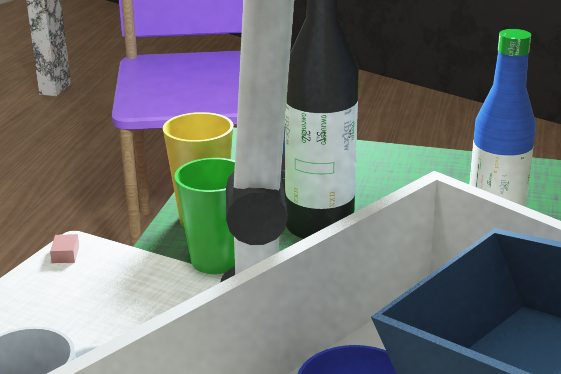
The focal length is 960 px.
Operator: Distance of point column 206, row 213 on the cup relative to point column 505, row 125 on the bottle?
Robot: 30.6 cm
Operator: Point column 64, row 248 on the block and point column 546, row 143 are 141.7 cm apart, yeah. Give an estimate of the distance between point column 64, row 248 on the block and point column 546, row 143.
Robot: 141.7 cm
